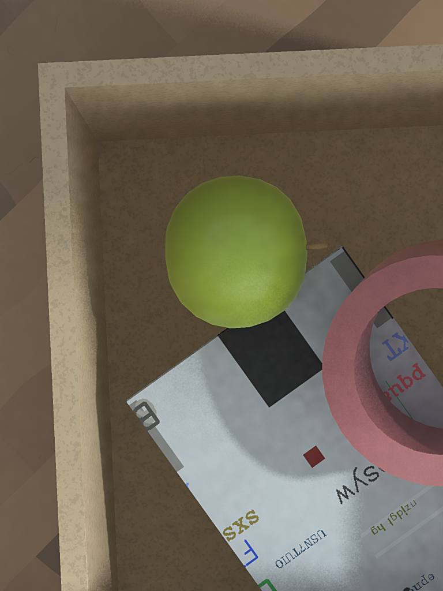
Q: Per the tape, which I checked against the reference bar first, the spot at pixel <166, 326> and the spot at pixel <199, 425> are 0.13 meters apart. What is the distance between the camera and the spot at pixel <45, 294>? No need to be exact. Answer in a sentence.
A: The spot at pixel <45, 294> has a depth from the camera of 1.02 meters.
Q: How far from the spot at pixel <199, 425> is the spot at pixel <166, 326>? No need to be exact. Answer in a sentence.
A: The straight-line distance between the spot at pixel <166, 326> and the spot at pixel <199, 425> is 0.13 meters.
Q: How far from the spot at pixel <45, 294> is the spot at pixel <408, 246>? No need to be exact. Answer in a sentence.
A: The distance from the spot at pixel <408, 246> to the spot at pixel <45, 294> is 0.2 meters.
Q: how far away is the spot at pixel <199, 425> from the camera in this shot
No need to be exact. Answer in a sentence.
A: Measured from the camera, the spot at pixel <199, 425> is 0.9 meters away.
